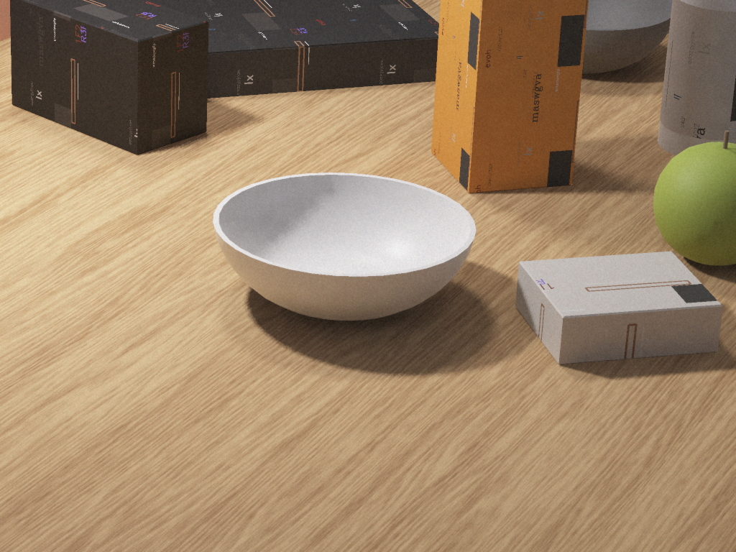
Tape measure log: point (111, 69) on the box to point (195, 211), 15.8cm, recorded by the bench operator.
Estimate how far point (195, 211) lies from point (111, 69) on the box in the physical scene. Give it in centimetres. 15.8cm.
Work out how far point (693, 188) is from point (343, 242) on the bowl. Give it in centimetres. Around 24.5cm.
